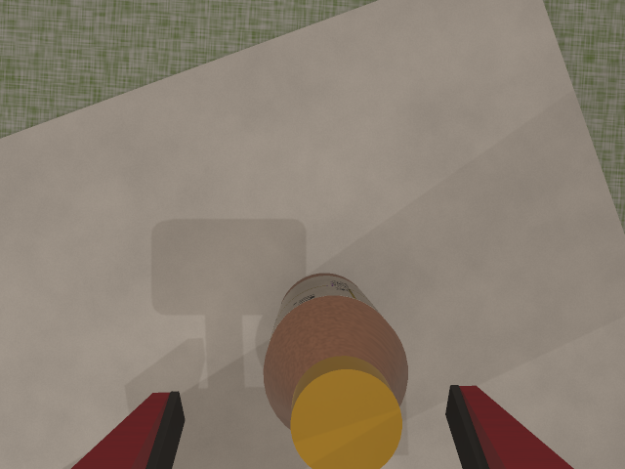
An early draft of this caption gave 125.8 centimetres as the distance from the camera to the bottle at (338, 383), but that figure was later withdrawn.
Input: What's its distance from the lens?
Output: 12.7 centimetres
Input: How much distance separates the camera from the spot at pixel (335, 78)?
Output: 26.7 centimetres
